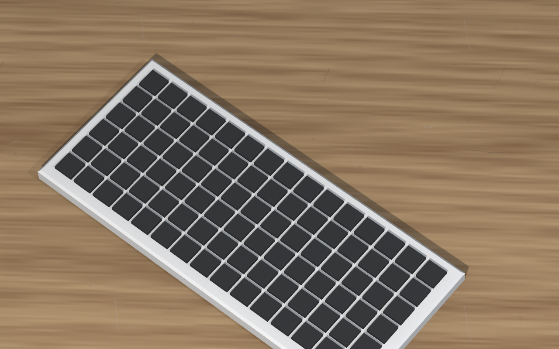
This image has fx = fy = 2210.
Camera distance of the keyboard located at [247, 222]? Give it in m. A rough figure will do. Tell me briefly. 1.6 metres.
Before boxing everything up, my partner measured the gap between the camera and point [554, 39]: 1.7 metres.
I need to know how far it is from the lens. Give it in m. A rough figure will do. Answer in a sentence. It's 1.7 metres.
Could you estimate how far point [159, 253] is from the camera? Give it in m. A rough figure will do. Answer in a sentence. The depth is 1.6 metres.
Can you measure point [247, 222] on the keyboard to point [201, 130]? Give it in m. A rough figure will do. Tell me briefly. Straight line: 0.1 metres.
